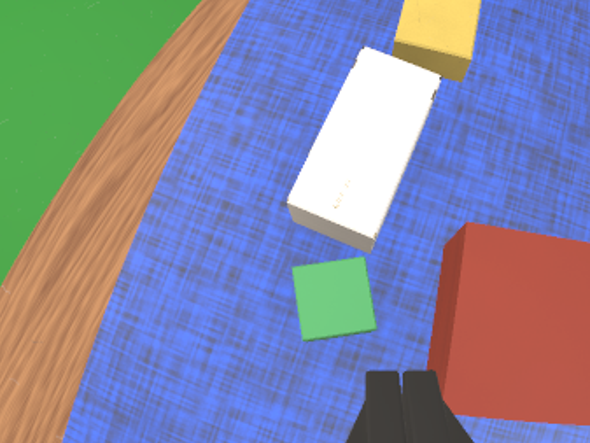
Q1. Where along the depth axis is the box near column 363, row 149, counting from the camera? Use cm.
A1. Approximately 17.4 cm.

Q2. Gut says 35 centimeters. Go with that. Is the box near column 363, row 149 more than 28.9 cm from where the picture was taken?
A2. No.

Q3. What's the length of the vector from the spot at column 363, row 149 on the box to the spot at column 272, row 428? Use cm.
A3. Approximately 10.3 cm.

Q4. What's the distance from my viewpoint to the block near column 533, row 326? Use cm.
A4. Approximately 14.5 cm.

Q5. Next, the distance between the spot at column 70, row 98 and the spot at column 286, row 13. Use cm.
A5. Approximately 81.5 cm.

